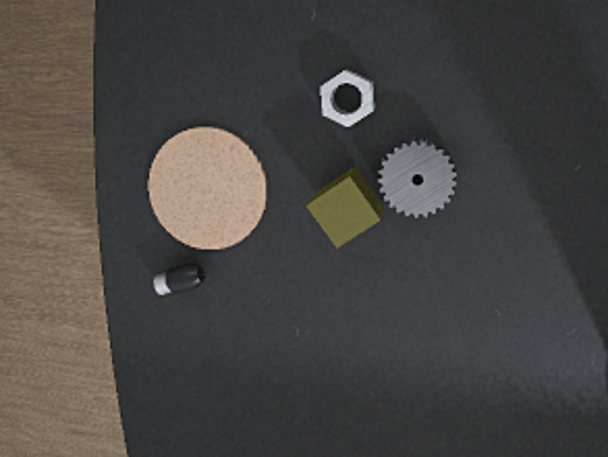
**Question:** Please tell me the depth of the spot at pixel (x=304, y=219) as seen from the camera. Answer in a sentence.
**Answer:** I'd estimate 450 millimetres.

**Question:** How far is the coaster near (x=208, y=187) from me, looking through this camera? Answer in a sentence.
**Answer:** The camera is 452 millimetres from the coaster near (x=208, y=187).

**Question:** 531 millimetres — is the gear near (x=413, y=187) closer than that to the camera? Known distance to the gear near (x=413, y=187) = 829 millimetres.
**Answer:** no

